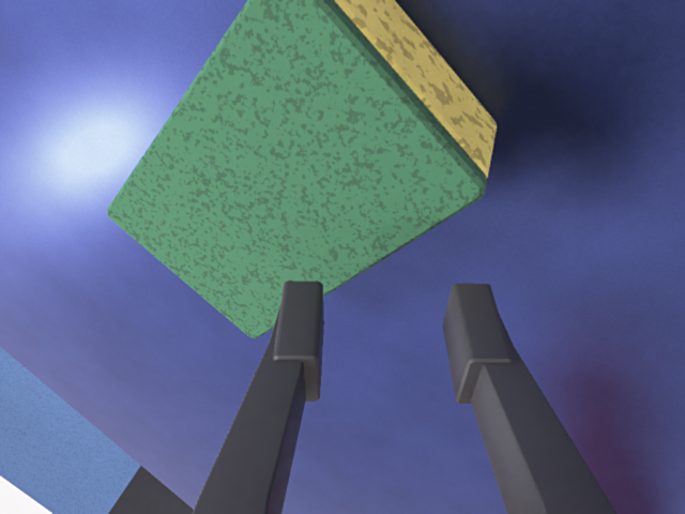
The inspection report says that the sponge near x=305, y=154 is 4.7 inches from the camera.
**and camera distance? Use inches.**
4.7 inches.

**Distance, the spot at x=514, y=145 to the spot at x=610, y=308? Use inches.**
Roughly 2.8 inches.

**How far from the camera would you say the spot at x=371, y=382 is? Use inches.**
Roughly 9.2 inches.

